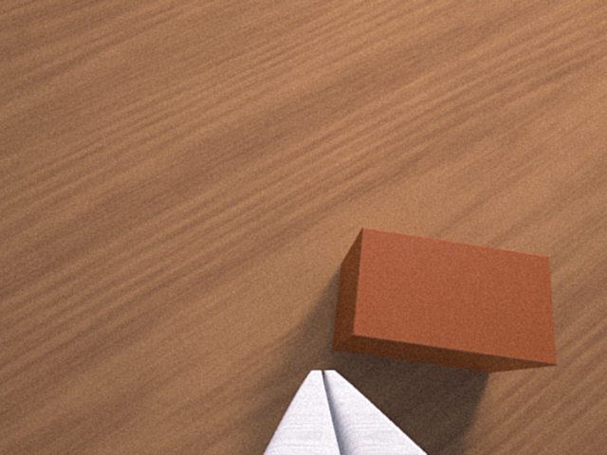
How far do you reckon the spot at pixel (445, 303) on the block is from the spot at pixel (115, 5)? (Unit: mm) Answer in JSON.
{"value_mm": 272}

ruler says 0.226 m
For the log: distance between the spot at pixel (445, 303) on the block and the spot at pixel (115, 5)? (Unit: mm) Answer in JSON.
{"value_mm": 226}

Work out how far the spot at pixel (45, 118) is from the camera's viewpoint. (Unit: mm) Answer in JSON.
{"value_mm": 214}

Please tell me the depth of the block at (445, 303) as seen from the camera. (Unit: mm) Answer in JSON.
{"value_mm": 151}

